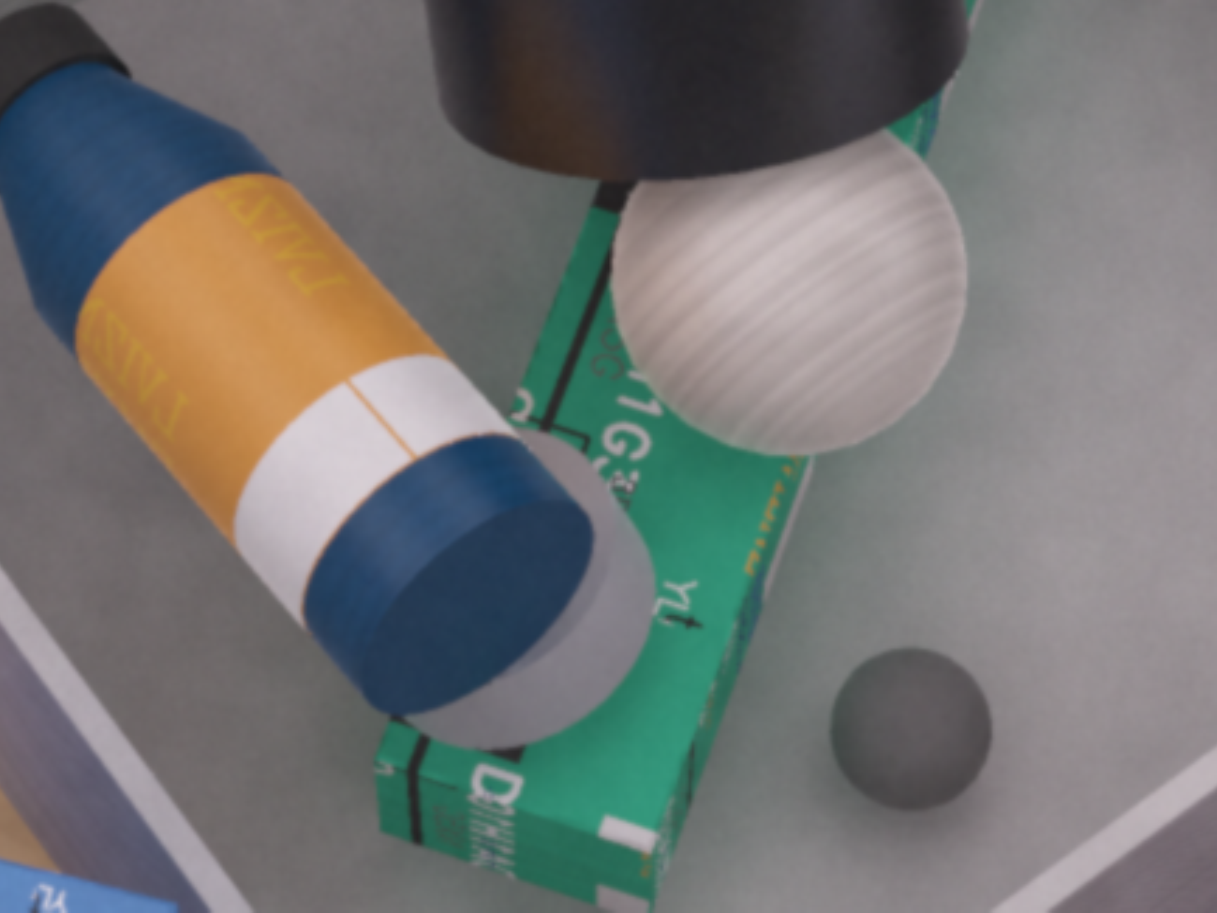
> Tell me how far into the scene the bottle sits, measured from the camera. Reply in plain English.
The depth is 0.85 m.
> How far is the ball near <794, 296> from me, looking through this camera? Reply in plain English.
Depth: 0.86 m.
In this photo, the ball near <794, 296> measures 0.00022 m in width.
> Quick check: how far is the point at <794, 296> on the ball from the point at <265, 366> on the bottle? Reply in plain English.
It's about 0.08 m.
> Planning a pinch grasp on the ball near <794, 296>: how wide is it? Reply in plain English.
Roughly 0.05 m. The 0.00022 m figure must have the wrong number or unit.
